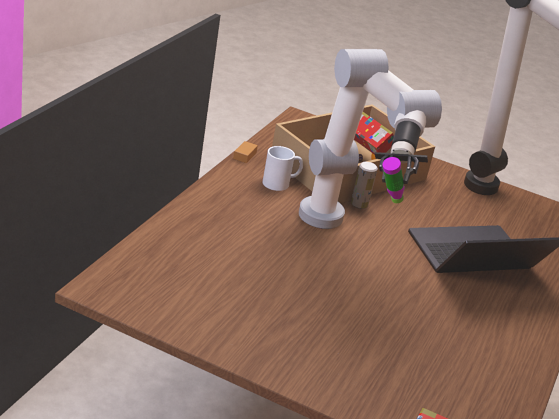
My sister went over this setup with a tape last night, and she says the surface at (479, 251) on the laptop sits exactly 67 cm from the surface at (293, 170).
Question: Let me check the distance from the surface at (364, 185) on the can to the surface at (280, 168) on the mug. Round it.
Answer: 25 cm

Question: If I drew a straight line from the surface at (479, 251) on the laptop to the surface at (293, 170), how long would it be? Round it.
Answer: 67 cm

